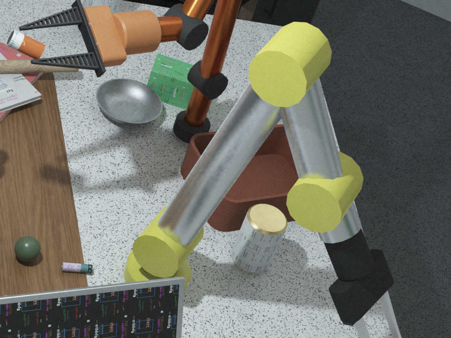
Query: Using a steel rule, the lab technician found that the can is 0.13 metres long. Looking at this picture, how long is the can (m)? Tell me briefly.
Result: 0.13 metres end to end.
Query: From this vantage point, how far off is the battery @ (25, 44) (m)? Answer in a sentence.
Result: It's 1.52 metres away.
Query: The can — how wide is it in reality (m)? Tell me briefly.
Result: 0.07 metres
